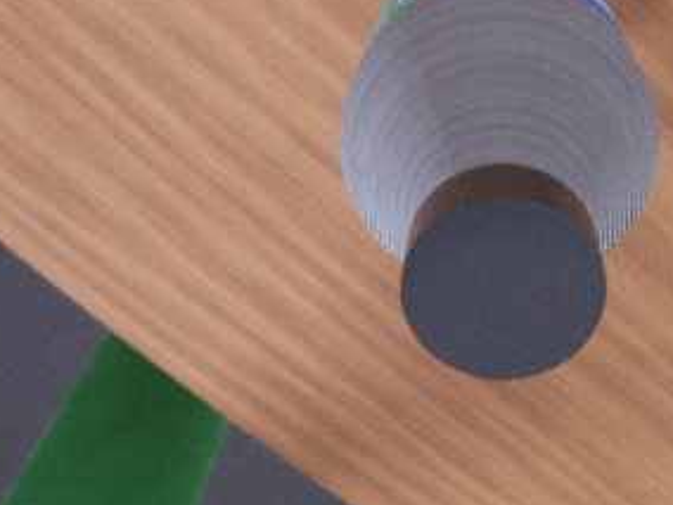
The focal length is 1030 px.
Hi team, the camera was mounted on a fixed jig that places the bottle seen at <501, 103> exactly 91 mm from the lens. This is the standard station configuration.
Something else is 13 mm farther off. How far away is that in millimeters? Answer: 104
